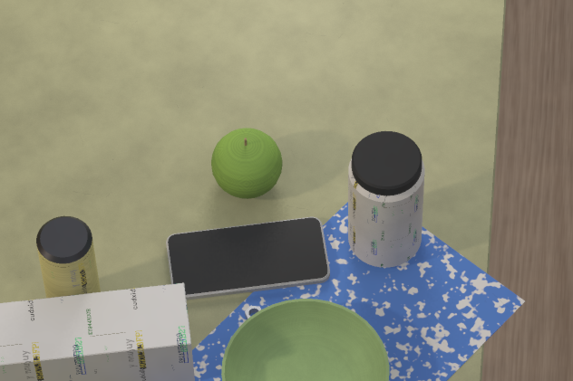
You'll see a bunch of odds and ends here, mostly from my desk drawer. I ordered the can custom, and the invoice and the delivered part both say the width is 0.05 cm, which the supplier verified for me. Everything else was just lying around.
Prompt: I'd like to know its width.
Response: It looks closer to 0.05 m, so I'd double-check that 0.05 cm.

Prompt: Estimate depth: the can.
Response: 2.46 m

